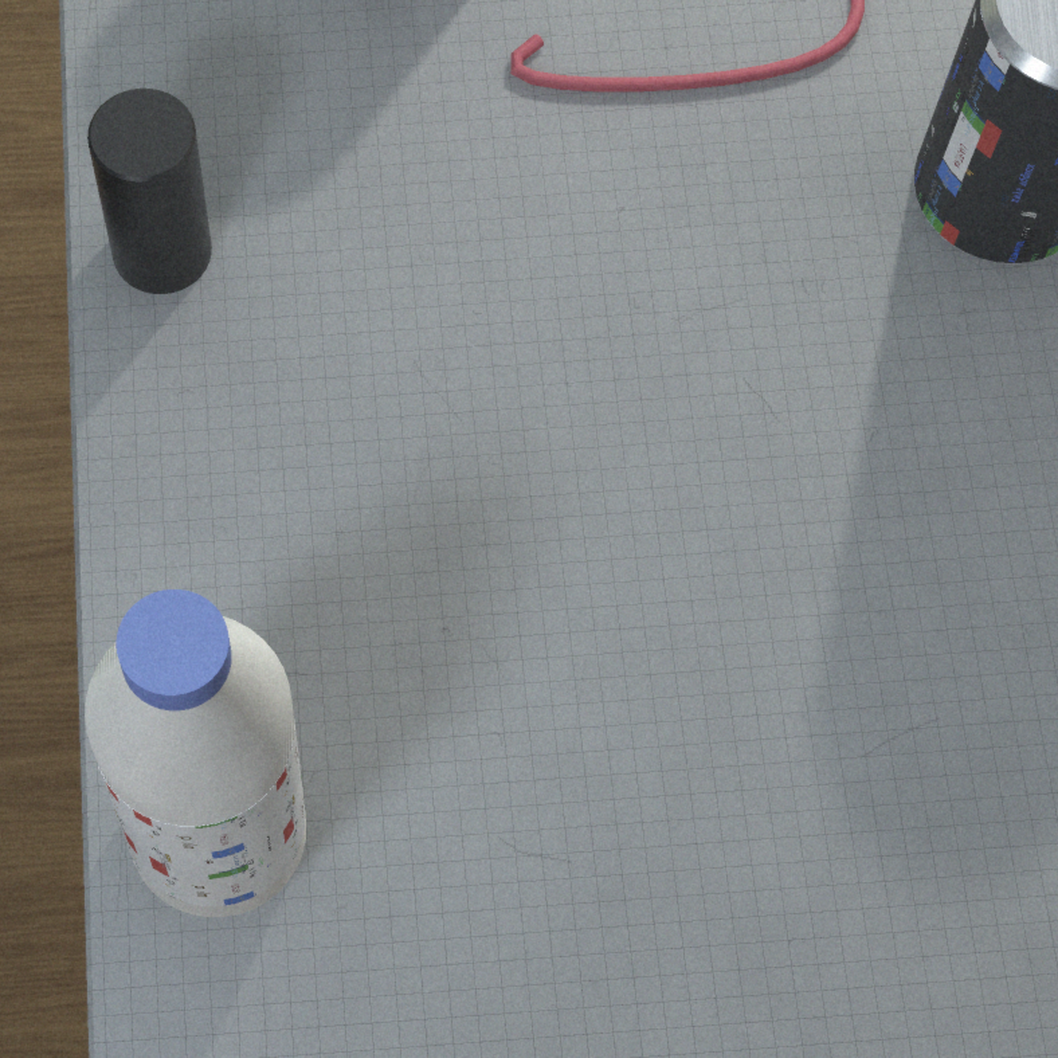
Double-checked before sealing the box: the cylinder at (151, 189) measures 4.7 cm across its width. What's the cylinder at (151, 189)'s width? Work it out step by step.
Real span: about 4.7 cm, as given
There's nothing to calculate: the width is 4.7 cm.
